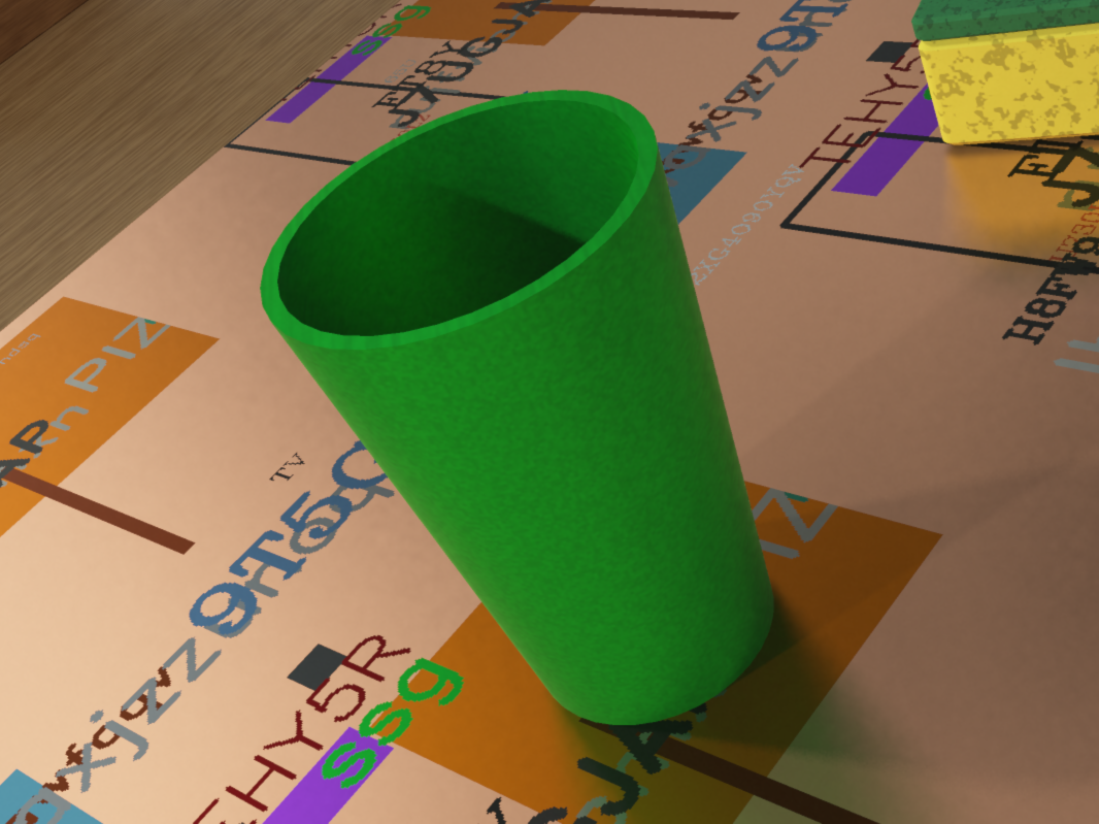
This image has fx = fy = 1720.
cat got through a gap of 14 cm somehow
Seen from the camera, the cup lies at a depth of 25 cm.
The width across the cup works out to 6 cm.
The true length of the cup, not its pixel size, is 11 cm.
